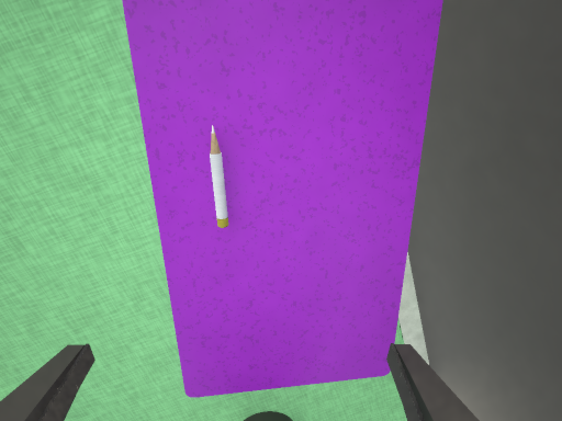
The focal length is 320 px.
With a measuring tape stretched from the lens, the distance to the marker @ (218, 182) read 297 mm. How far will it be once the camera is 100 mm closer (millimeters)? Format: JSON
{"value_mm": 197}

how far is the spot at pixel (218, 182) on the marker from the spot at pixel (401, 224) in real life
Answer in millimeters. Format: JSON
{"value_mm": 202}

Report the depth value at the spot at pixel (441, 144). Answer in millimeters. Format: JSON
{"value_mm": 798}

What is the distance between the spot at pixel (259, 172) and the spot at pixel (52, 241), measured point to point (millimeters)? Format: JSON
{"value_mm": 215}

